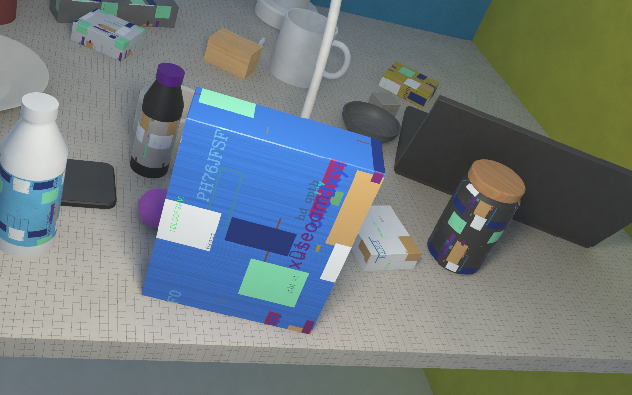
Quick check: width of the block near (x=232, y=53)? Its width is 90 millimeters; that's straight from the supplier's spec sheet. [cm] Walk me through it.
True size ~ 9.0 cm (your figure)
No estimate is needed, so the answer is 9.0 cm.
